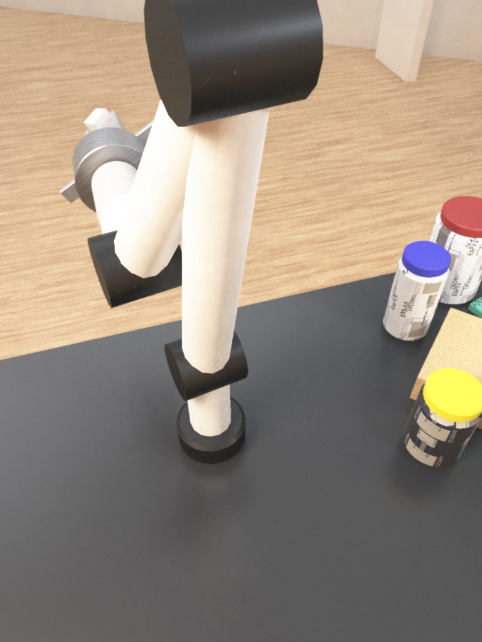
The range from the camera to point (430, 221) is 2.07 m.
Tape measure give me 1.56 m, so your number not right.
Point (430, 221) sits 1.56 m from the camera.
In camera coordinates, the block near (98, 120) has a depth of 0.46 m.
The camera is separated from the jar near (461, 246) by 0.52 m.
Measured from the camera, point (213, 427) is 0.43 m away.
